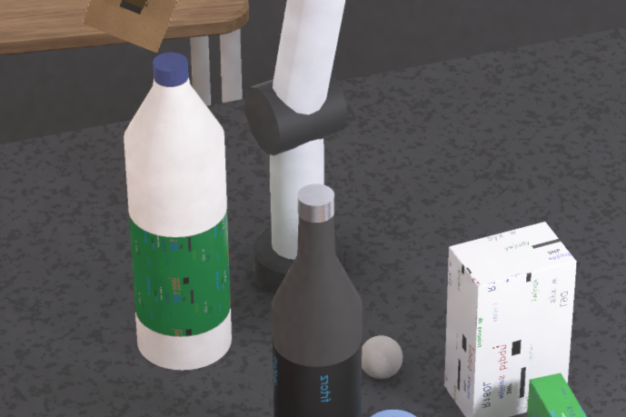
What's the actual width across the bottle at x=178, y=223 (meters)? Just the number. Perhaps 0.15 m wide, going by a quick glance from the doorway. 0.09
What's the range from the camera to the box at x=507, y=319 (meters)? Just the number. 2.28
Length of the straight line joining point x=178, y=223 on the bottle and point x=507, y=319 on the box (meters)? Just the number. 0.3
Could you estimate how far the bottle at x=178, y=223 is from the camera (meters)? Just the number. 2.29
